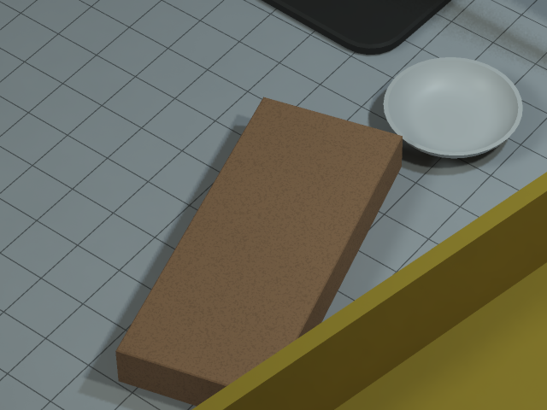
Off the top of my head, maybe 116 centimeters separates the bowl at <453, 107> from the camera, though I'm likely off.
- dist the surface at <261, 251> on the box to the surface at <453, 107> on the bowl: 20 centimeters
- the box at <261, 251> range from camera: 150 centimeters
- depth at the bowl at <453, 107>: 162 centimeters
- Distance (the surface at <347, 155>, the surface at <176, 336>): 19 centimeters
